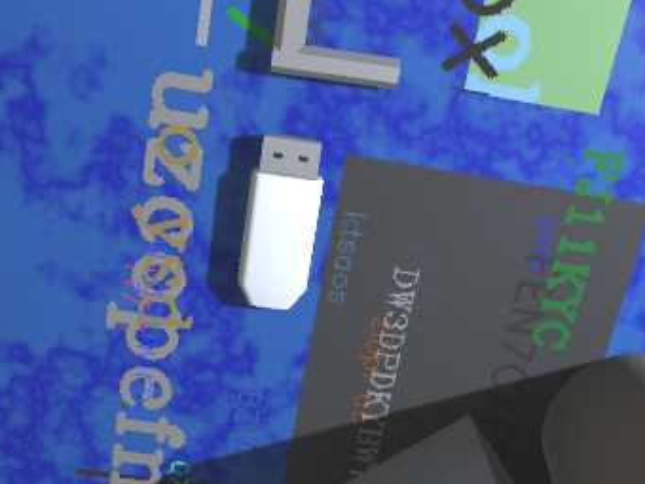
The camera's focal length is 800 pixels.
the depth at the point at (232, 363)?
8.5 in.
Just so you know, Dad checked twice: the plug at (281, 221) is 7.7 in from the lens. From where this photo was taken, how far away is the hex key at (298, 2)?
7.1 in.
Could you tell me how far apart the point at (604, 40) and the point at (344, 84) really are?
2.5 in.
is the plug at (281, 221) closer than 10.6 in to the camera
Yes.
